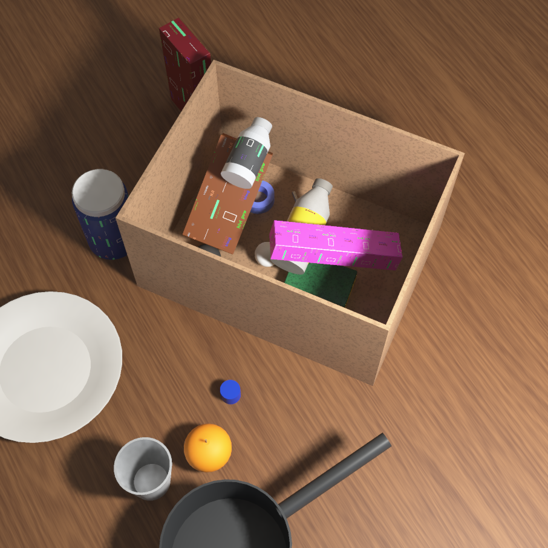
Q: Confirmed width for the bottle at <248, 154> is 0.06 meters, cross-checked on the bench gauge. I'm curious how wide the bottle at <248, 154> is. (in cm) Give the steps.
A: Actual size ≈ 6.0 cm (as stated)
No estimate is needed, so the answer is 6.0 cm.
